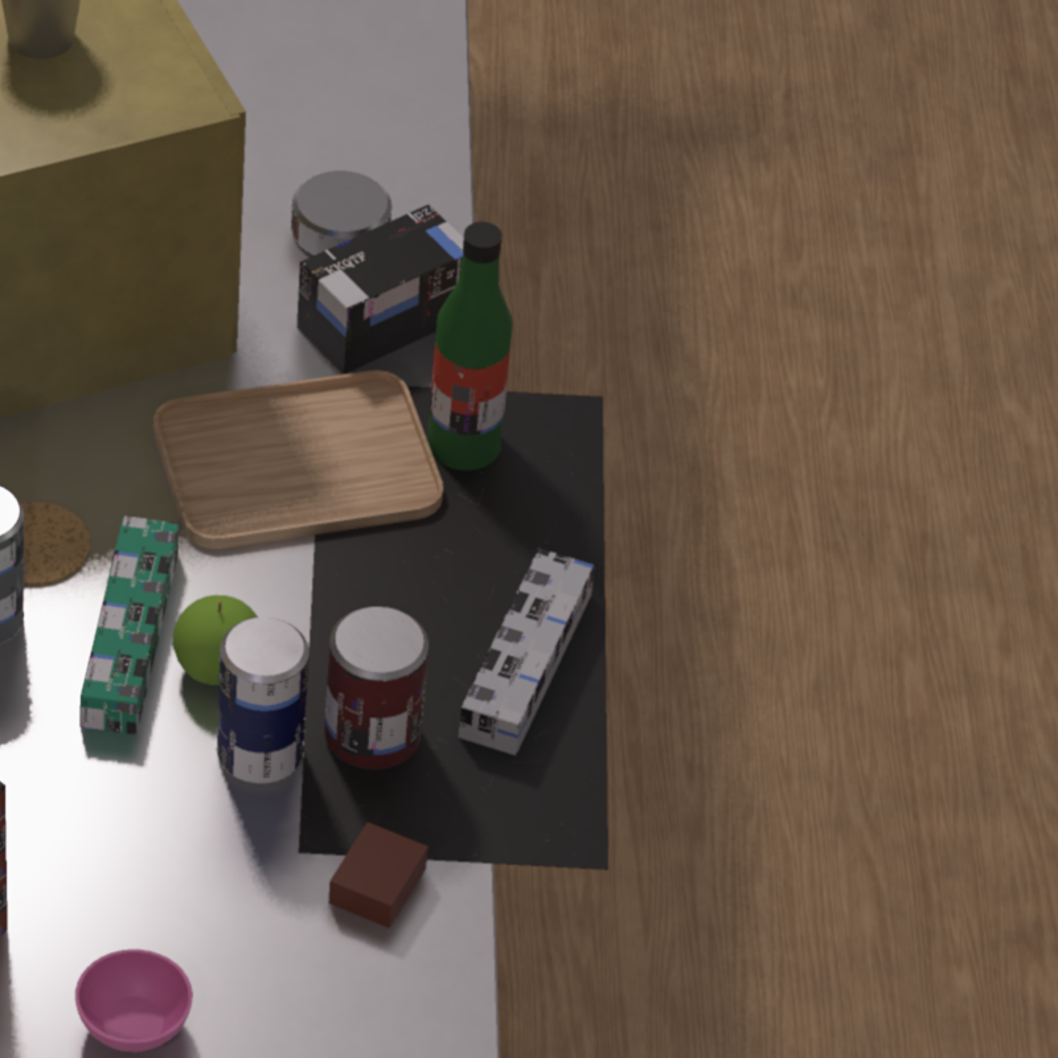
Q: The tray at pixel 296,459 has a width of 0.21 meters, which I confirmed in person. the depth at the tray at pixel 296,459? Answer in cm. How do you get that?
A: Real size ≈ 21.0 cm (your figure)
Opposite edges: (168, 478), (426, 439)
Size in pixels = √((426 - 168)² + (478 - 439)²) = 261 px
Focal length ≈ 4420 px
Distance from the camera = focal length · real size / size in pixels = 4420 · 21.0 / 261 = 355.6 cm
